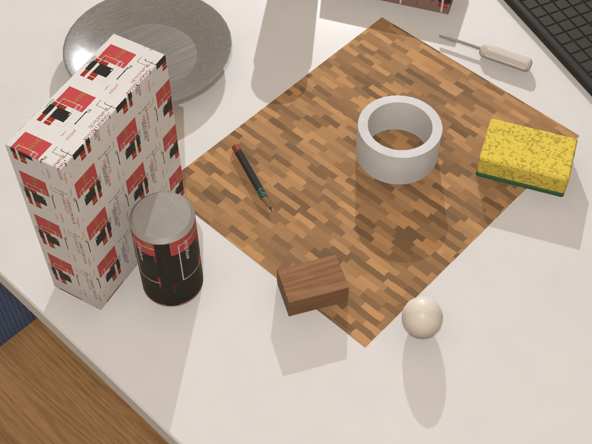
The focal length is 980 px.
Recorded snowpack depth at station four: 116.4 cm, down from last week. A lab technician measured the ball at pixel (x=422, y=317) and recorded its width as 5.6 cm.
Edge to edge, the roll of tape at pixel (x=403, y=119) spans 12.8 cm.
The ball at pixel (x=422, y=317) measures 5.6 cm across.
